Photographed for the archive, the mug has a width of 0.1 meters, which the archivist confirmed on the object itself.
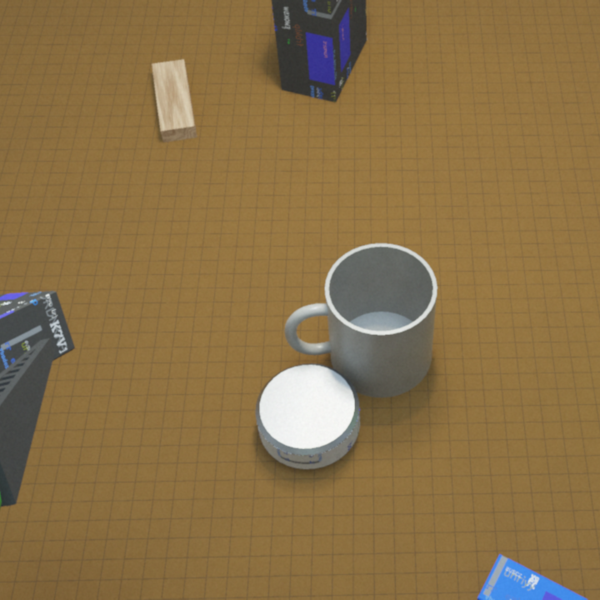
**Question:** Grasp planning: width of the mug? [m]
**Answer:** 0.1 meters

